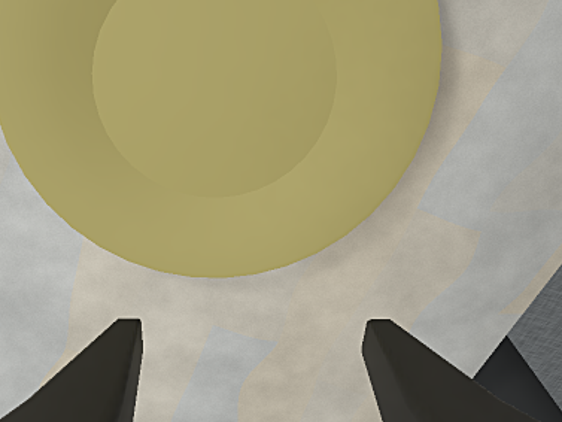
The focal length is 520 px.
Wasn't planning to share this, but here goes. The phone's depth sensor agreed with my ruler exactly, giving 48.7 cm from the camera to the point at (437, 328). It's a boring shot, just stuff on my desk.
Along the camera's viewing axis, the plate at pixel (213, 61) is 34.4 cm out.
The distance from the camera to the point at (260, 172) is 38.6 cm.
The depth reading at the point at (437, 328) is 48.7 cm.
